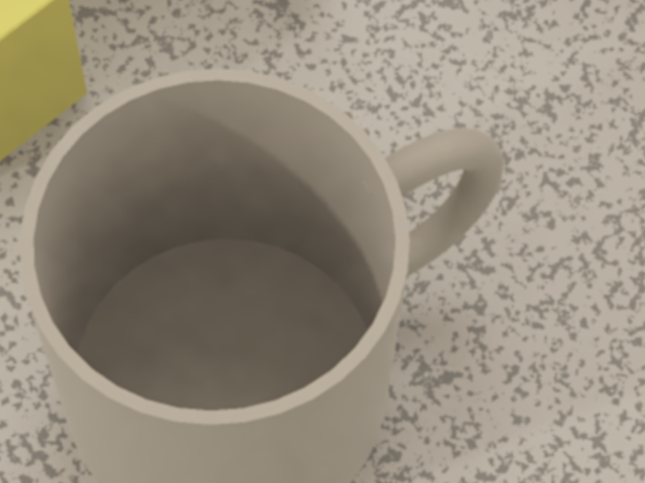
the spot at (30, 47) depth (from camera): 48.6 cm
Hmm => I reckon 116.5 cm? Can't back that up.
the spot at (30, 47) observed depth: 48.6 cm
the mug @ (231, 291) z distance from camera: 50.2 cm
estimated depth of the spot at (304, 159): 45.2 cm
